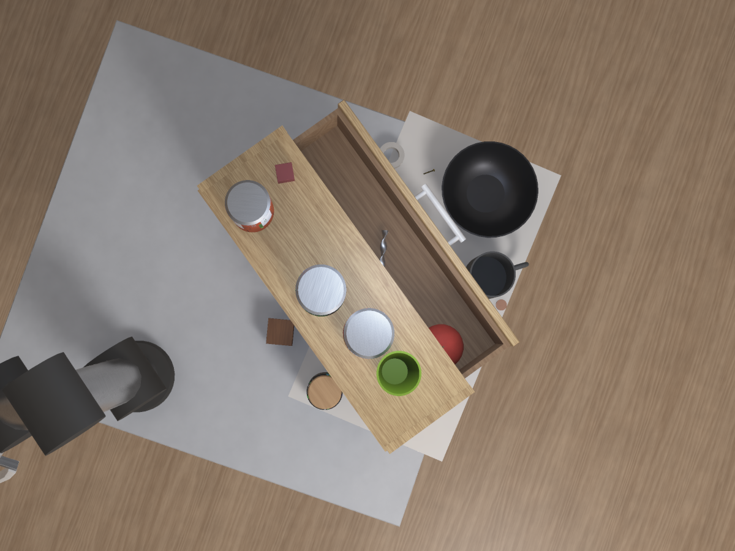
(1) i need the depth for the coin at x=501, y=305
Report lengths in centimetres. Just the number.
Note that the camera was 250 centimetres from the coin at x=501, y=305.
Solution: 250
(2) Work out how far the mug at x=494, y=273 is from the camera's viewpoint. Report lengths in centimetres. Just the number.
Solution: 250
